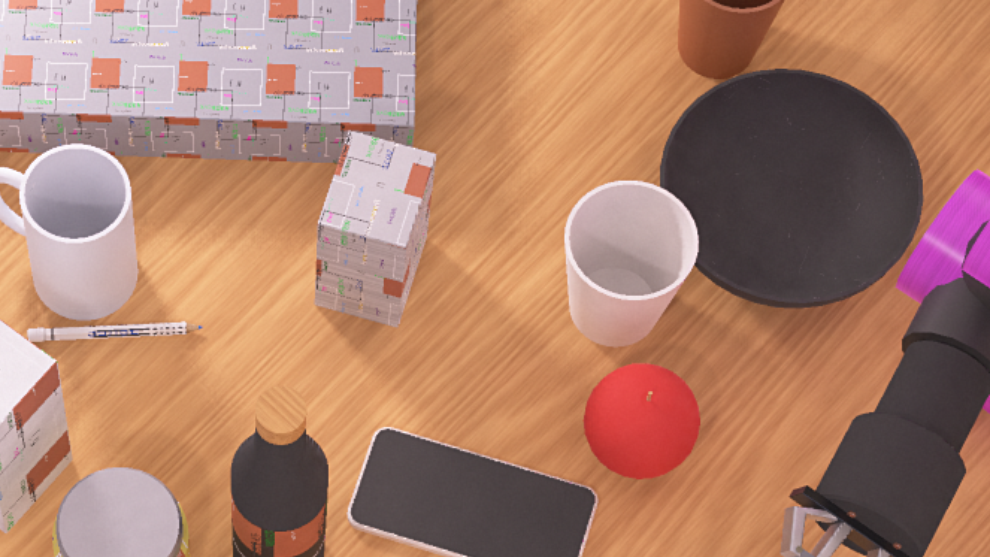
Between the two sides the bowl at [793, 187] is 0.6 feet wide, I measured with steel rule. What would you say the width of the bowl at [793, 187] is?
0.6 feet

